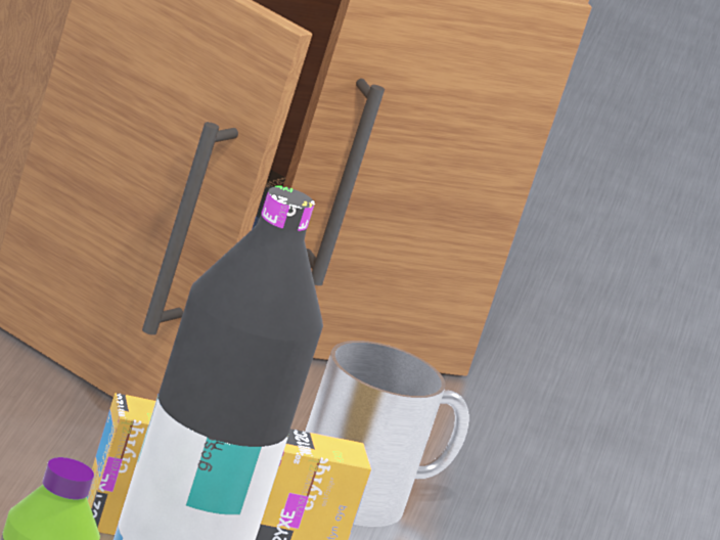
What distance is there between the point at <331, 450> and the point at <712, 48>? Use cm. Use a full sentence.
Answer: A straight line from the point at <331, 450> to the point at <712, 48> would be 149 centimetres long.
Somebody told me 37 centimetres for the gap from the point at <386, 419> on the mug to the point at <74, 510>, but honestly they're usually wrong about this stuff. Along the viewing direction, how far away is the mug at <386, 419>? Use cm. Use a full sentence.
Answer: The range from the camera to the mug at <386, 419> is 281 centimetres.
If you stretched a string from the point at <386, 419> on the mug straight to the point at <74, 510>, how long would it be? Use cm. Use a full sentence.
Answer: As the crow flies, the point at <386, 419> on the mug to the point at <74, 510> is 39 centimetres.
